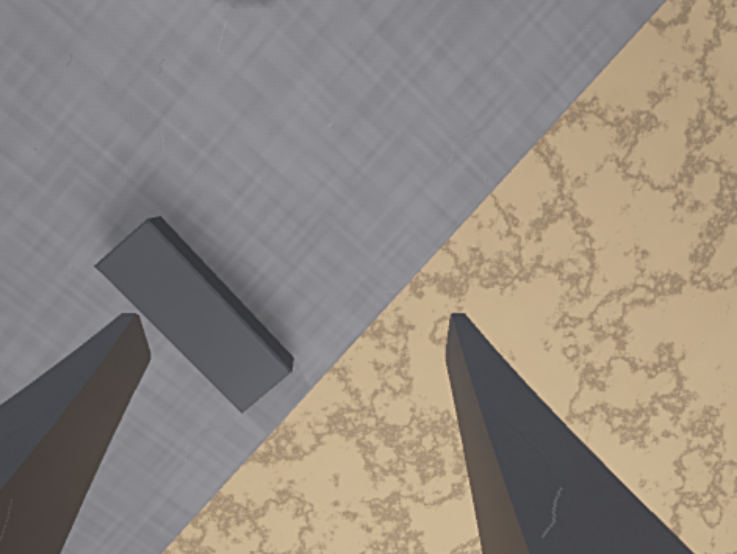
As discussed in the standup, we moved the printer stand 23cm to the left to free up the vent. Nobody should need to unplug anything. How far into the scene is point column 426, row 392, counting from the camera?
Measured from the camera, point column 426, row 392 is 121cm away.
